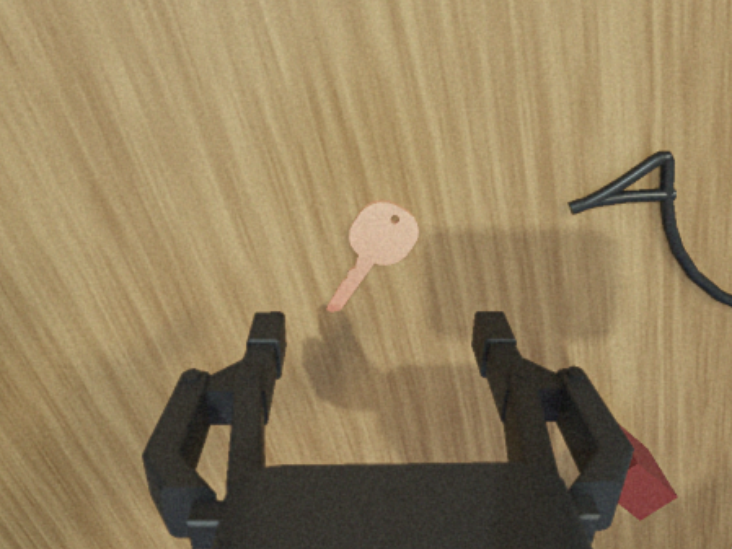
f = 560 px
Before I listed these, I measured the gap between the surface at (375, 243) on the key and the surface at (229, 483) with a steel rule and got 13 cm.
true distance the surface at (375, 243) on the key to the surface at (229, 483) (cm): 13
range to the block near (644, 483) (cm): 26.8
